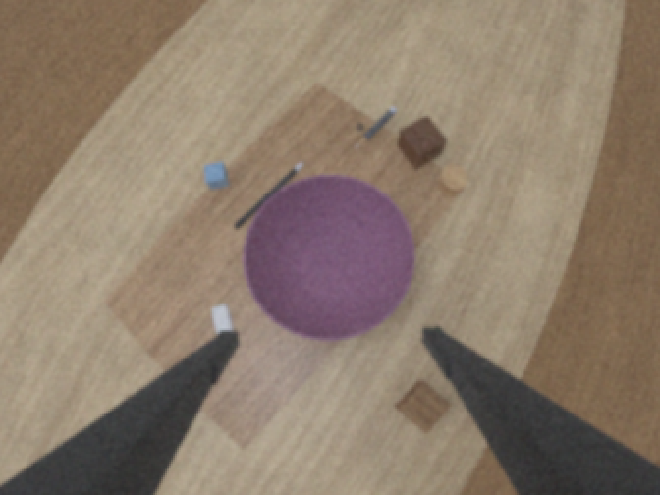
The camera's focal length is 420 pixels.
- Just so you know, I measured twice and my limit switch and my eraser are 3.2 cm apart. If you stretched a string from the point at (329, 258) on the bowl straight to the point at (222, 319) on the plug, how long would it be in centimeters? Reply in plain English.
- A string stretched from the point at (329, 258) on the bowl to the point at (222, 319) on the plug would measure 15 cm.
